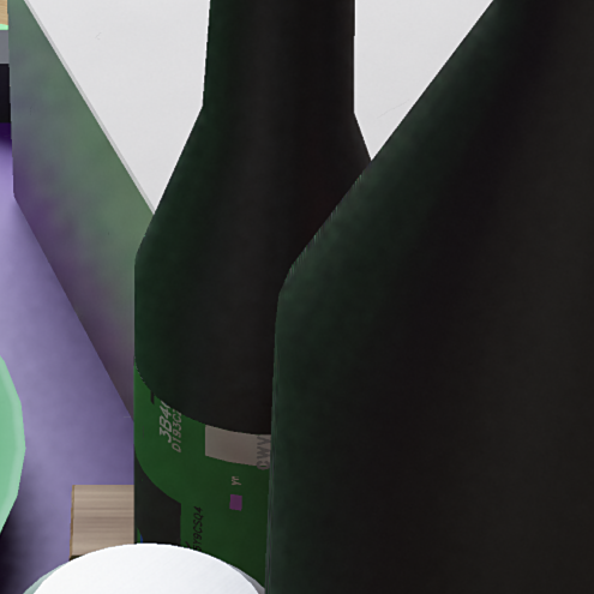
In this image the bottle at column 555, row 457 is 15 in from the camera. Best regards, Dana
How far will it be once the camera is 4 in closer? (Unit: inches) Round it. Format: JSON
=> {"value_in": 11}
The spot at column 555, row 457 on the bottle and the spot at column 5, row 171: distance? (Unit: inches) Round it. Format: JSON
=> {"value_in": 23}
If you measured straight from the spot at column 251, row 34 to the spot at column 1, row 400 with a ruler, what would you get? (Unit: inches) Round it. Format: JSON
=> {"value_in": 10}
